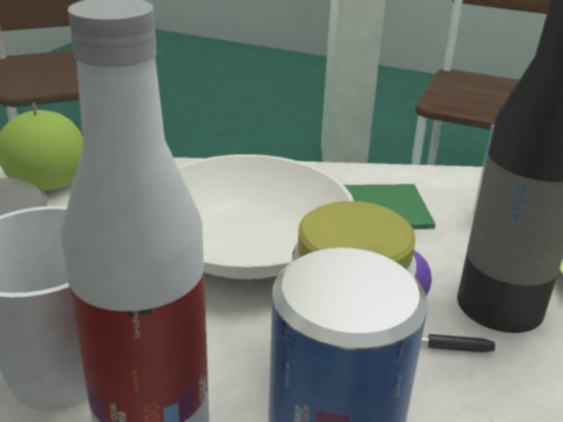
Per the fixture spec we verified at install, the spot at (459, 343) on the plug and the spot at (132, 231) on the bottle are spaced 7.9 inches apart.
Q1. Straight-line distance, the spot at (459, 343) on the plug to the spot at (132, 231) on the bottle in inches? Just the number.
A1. 7.9

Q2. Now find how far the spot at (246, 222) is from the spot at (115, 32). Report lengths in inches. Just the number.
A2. 10.3

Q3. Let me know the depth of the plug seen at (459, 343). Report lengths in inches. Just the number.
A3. 13.4

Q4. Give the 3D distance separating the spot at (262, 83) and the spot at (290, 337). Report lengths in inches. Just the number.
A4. 103.8

